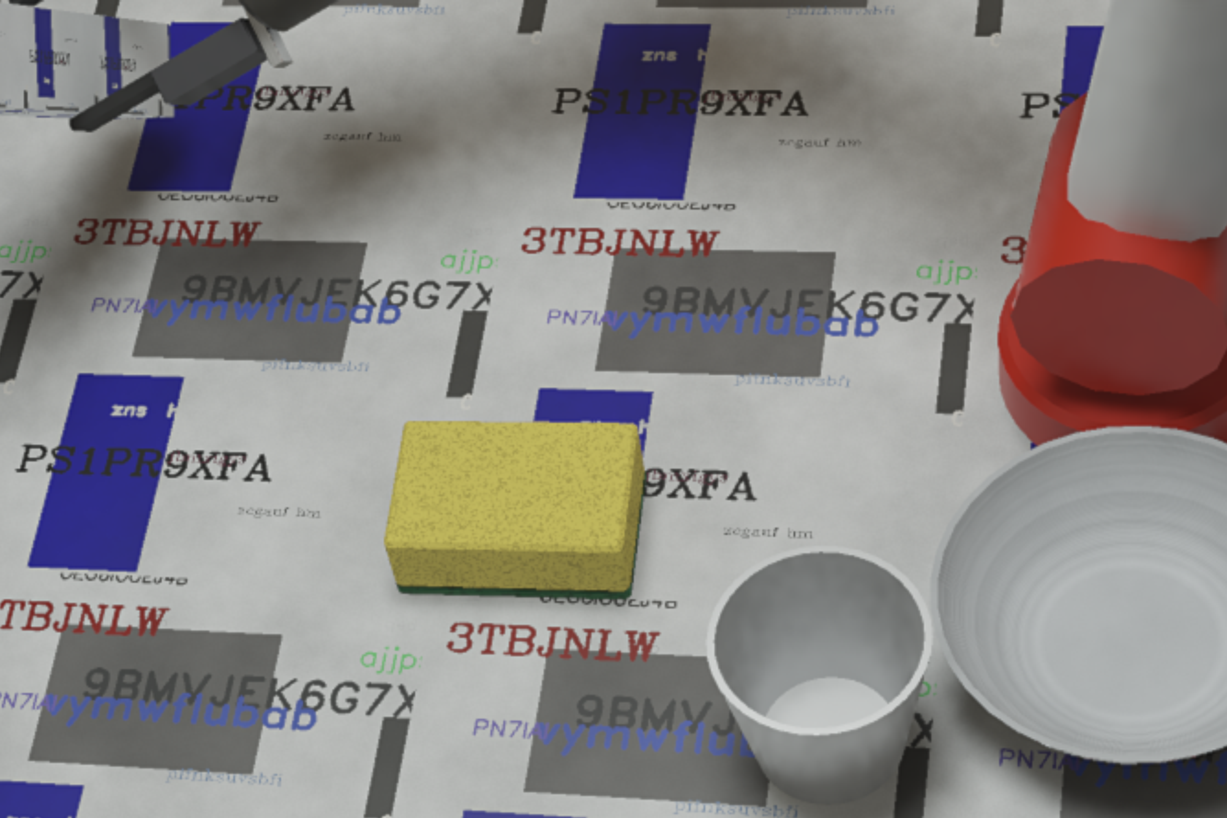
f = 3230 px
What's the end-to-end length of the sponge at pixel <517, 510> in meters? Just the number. 0.11
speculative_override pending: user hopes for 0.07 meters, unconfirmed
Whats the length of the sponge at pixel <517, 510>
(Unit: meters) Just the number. 0.11
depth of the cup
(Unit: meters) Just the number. 1.35
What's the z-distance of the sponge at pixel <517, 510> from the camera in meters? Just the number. 1.39
